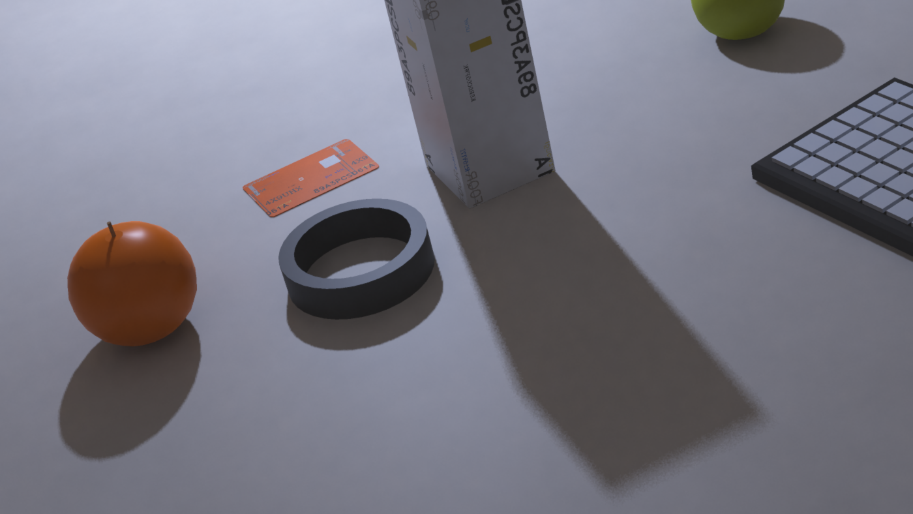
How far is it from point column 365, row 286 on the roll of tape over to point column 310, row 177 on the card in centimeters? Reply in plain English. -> ~18.1 cm
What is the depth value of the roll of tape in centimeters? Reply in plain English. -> 102.1 cm from the camera.
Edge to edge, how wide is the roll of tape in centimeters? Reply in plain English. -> About 9.4 cm across.
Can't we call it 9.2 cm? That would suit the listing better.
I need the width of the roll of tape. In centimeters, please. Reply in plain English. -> 9.4 cm or so.
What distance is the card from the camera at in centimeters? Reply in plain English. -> The card sits about 117.9 cm away.
